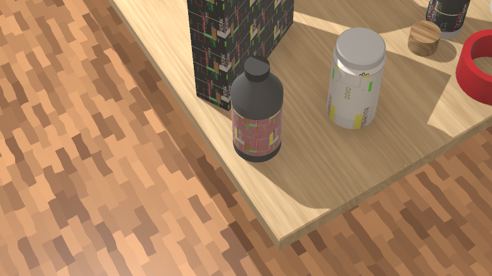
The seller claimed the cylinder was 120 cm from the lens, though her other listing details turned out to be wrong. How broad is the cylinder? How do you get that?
Depth: about 109.1 cm
Edges: (409, 34), (438, 42)
Size in pixels = sqrt((438 - 409)^2 + (42 - 34)^2) = 30 px
Focal length: about 770 px
Actual size = depth * size in pixels / focal length = 109.1 * 30 / 770 = 4.3 cm
